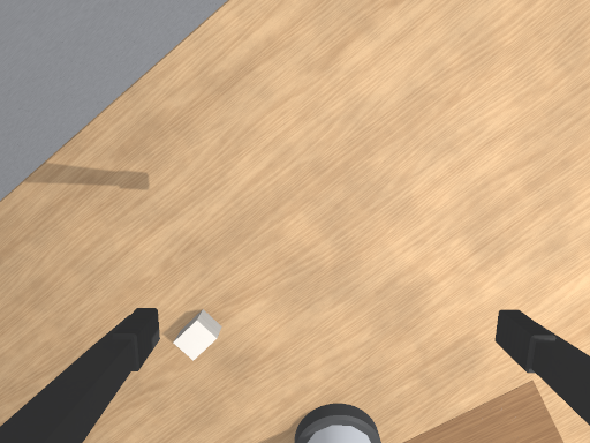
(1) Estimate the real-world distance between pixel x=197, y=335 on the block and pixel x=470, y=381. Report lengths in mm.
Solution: Straight line: 280 mm.
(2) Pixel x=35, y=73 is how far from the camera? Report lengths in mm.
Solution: Roughly 1081 mm from the viewpoint.
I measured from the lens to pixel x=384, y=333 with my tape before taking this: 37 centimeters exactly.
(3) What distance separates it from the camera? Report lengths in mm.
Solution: No need to estimate: it's 370 mm.
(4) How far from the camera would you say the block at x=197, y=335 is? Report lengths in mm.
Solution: It's 344 mm away.
